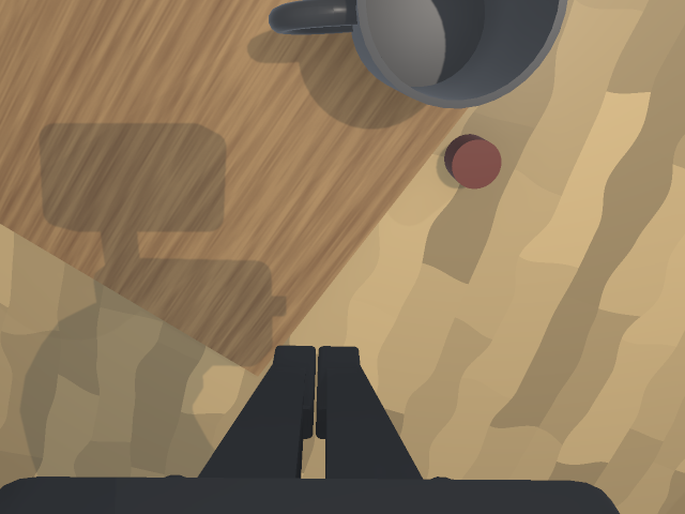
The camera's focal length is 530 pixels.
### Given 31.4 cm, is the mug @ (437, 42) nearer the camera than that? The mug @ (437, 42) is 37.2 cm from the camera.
no

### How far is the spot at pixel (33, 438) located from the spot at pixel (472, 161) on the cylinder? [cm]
47

